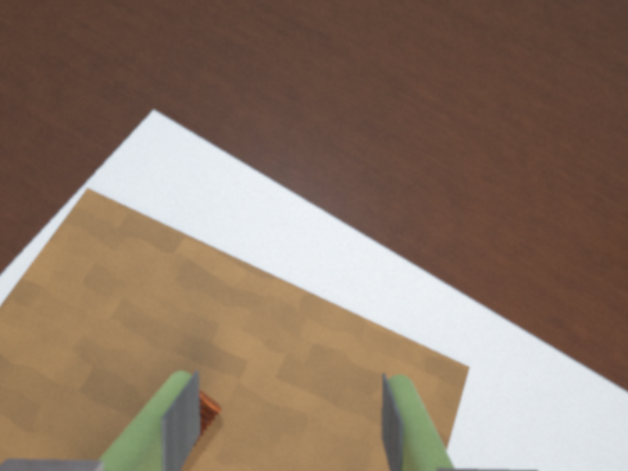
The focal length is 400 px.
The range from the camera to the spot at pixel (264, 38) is 55 in.
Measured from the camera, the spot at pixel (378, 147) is 52 in away.
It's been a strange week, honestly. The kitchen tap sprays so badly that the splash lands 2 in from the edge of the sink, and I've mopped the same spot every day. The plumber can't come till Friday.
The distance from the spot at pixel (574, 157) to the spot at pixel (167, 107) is 55 in.
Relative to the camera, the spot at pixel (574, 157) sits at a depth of 55 in.
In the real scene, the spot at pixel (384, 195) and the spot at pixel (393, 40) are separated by 25 in, point to point.
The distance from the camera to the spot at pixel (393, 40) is 58 in.
